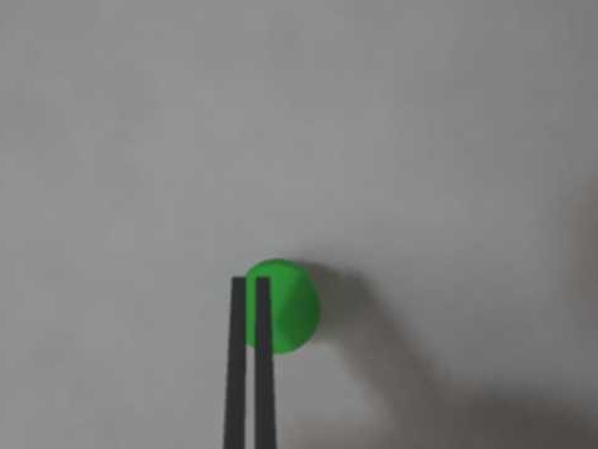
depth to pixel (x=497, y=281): 6 in
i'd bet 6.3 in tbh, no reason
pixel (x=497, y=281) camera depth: 6 in
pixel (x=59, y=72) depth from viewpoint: 5.9 in
